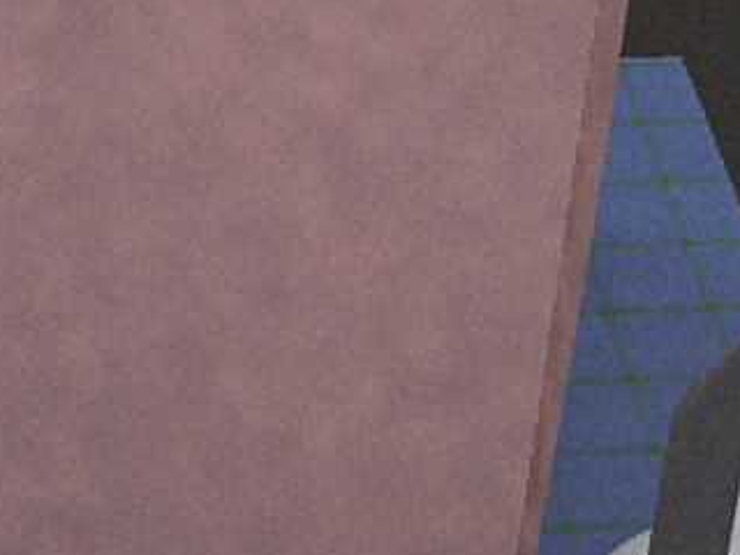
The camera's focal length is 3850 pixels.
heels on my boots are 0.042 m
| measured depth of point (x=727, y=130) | 3 m |
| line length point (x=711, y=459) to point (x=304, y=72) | 0.2 m |
